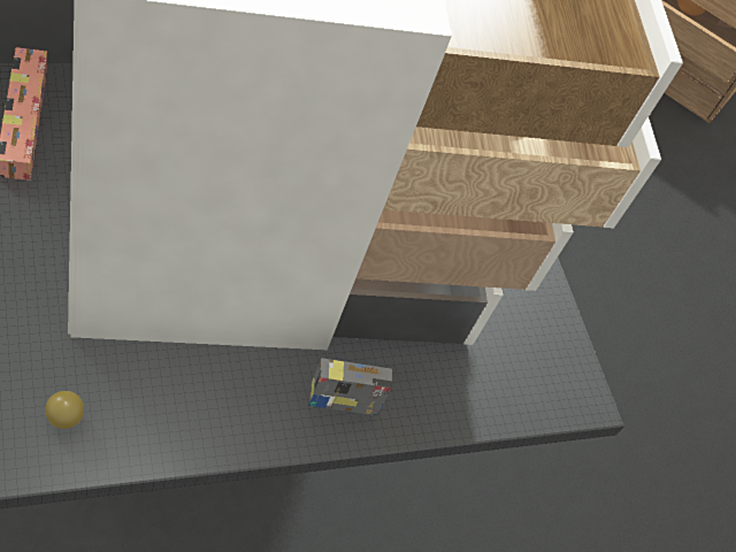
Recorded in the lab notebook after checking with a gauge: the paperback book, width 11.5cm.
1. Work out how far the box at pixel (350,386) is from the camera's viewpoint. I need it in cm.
Depth: 127.9 cm.
